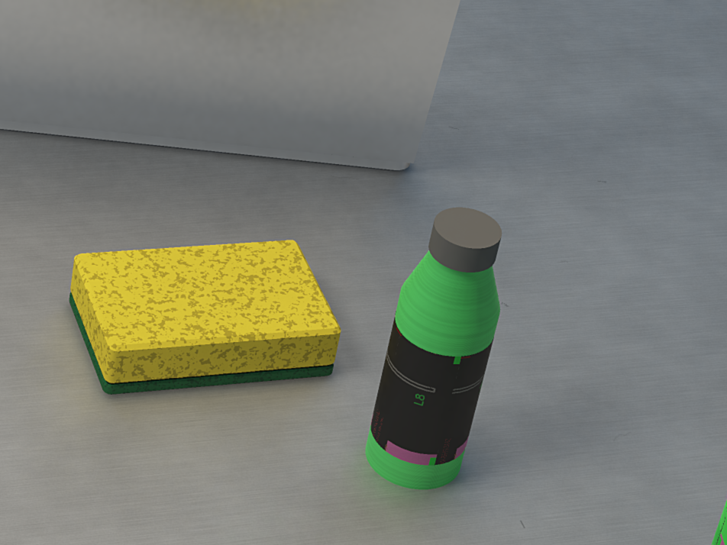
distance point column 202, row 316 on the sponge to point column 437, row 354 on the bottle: 13cm
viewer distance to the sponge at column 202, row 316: 116cm
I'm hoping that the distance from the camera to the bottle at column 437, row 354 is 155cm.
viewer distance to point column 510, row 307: 125cm
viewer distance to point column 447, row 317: 107cm
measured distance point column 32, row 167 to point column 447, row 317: 30cm
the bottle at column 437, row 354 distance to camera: 108cm
